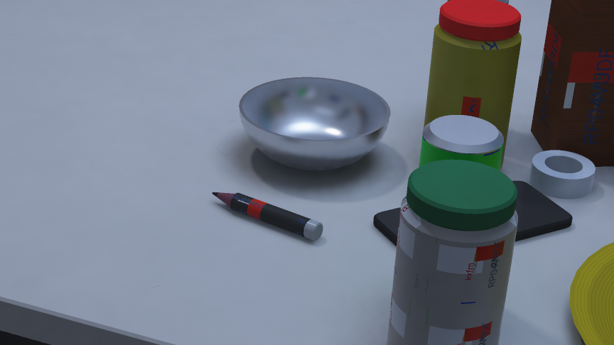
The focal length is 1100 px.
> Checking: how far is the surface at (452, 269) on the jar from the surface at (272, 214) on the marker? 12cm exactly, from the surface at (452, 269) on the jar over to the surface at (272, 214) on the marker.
12cm
